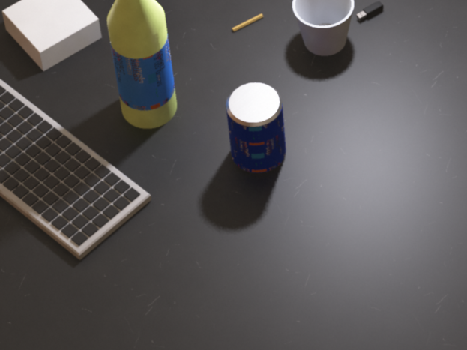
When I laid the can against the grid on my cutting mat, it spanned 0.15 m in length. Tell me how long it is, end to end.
0.15 m
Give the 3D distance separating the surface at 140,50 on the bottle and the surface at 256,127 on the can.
about 0.22 m
